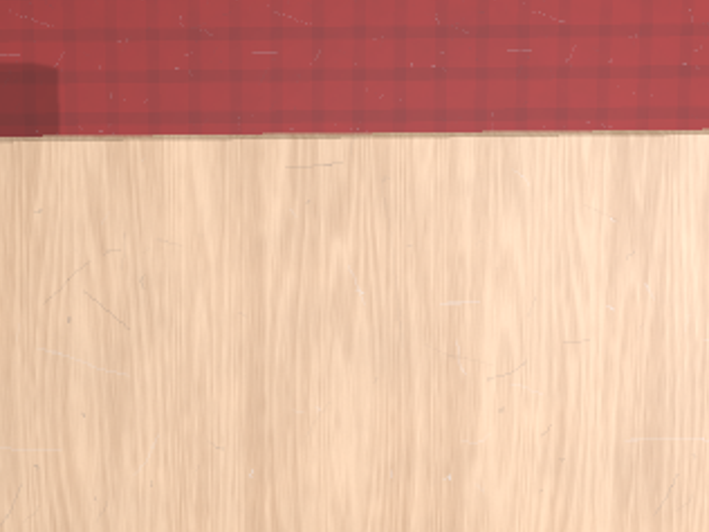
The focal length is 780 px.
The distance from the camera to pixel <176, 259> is 28.6 centimeters.
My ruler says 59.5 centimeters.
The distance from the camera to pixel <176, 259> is 59.5 centimeters.
